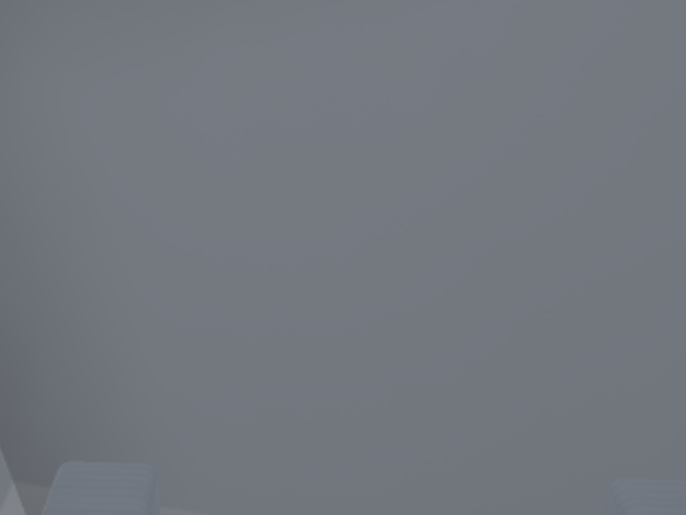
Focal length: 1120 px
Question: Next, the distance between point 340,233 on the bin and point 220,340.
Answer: about 32 millimetres

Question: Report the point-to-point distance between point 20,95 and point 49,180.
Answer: about 17 millimetres

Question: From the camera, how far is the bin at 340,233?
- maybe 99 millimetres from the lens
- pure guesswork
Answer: about 214 millimetres

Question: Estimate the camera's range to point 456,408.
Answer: about 229 millimetres

